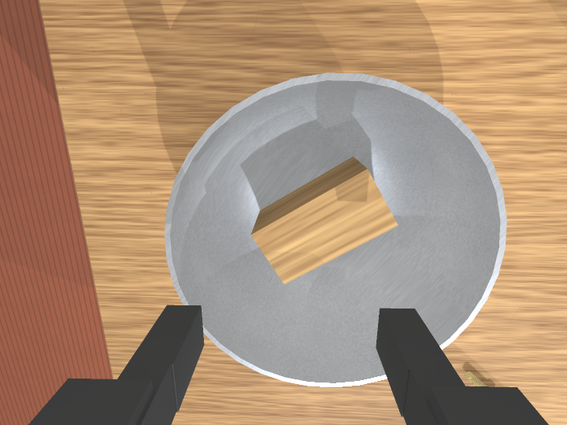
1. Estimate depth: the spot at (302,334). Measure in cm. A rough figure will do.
~21 cm.
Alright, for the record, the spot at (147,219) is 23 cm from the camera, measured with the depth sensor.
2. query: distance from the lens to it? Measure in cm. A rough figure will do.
23 cm.
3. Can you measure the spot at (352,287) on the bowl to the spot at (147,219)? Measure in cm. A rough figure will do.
~15 cm.
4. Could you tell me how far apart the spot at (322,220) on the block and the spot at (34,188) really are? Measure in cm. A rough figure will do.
~111 cm.
